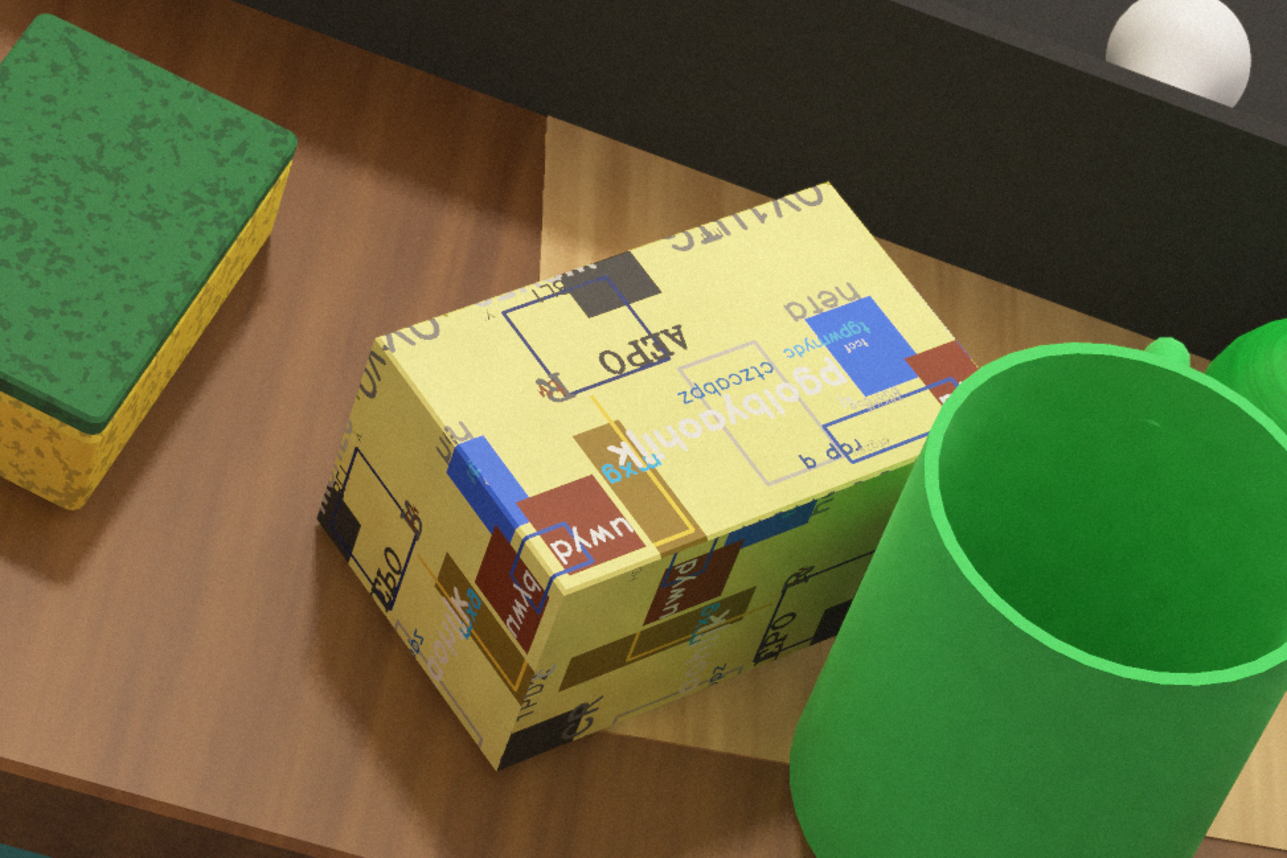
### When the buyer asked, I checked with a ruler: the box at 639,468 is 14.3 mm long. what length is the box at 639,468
14.3 mm can't be right. It looks like about 14.3 centimetres.

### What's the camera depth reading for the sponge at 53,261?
118.3 centimetres

